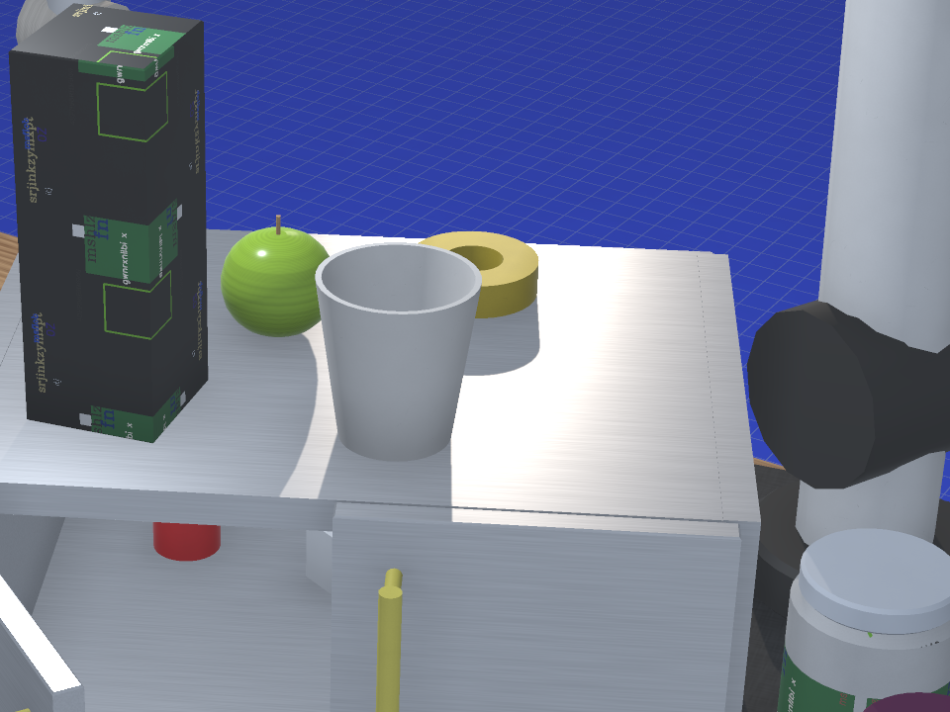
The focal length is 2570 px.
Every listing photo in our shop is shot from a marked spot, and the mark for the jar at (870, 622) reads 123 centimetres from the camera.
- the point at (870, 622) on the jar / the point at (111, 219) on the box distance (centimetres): 41
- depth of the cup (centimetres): 114
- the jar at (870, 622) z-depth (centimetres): 123
